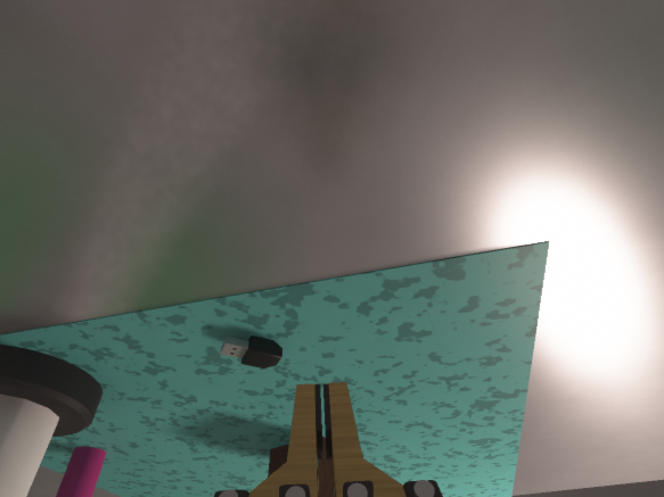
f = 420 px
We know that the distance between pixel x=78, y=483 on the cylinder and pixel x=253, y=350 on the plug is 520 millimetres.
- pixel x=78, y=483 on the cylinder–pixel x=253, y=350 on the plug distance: 520 millimetres
